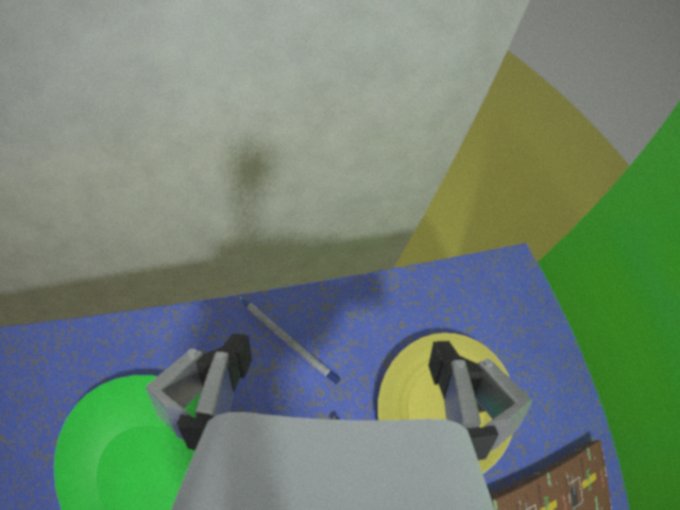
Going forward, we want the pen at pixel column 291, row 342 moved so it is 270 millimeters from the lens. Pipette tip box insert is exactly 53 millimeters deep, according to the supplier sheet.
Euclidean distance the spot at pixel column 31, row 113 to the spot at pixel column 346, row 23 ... 442 millimeters
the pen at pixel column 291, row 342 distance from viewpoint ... 303 millimeters
